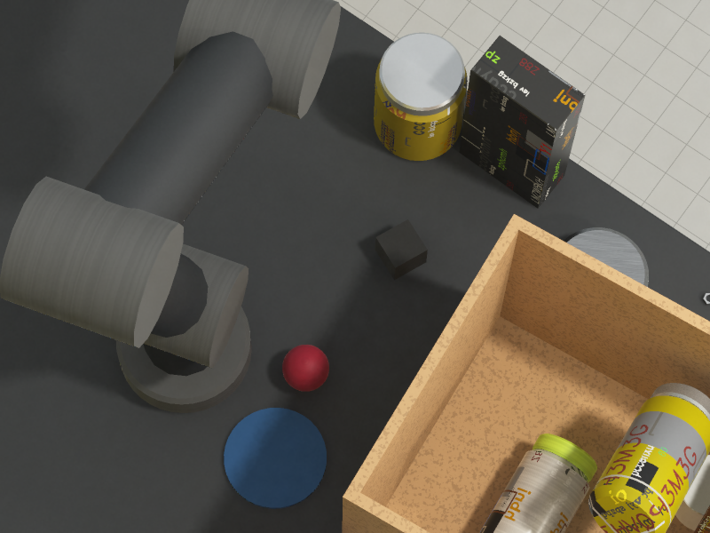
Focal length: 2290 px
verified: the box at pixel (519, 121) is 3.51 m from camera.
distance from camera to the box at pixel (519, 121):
3.51 m
